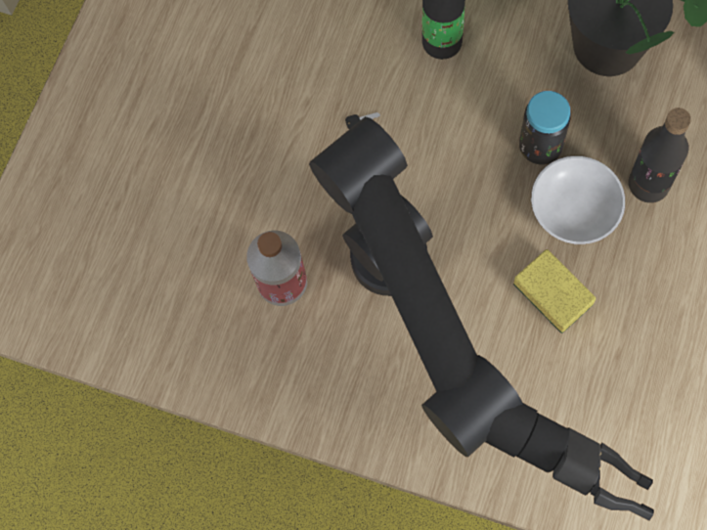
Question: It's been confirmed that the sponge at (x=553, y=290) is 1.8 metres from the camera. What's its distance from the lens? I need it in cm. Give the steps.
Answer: Depth ≈ 180.0 cm (from the question)
Answer: 180.0 cm
